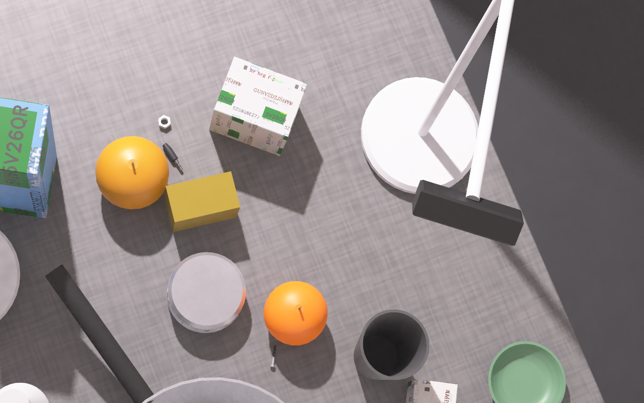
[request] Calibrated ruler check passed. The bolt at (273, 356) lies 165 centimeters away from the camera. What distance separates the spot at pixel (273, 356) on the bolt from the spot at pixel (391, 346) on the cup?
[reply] 14 centimeters.
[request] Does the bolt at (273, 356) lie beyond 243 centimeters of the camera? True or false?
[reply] False.
